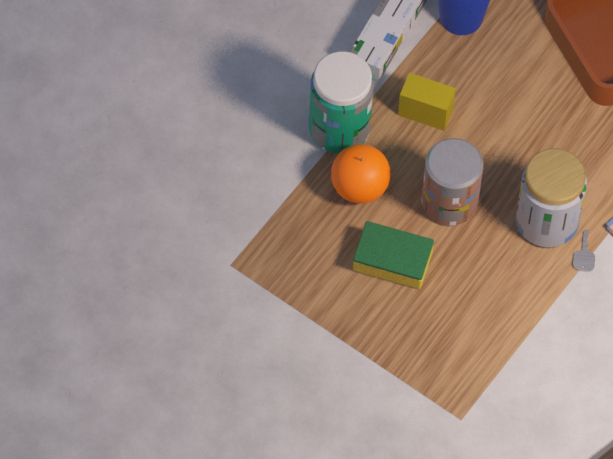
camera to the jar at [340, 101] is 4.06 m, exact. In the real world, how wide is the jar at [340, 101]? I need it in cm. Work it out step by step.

Distance = 406.0 cm, as given
Endpoints: (310, 99), (371, 104)
Apparent span = sqrt((371 - 310)**2 + (104 - 99)**2) = 61 px
Focal length ~ 3240 px
Actual span = distance * apparent span / focal length = 406.0 * 61 / 3240 = 7.6 cm
